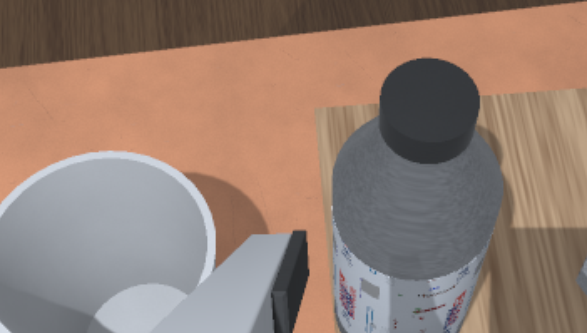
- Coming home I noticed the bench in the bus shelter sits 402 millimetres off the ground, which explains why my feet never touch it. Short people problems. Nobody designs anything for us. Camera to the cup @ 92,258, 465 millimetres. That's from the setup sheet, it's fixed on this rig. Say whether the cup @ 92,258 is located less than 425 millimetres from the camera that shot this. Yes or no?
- no
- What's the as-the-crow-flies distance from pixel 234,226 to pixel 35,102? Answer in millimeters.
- 142 millimetres
